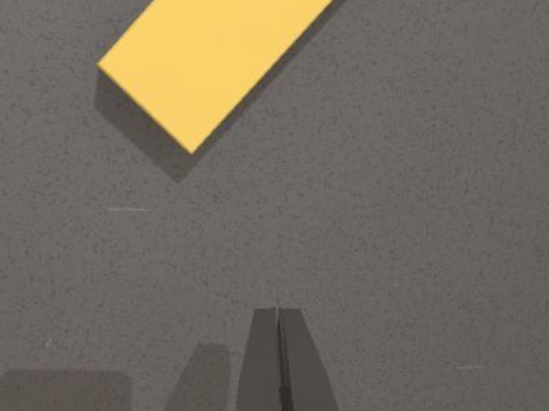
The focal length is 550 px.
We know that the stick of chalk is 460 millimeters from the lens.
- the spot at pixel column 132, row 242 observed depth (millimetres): 199
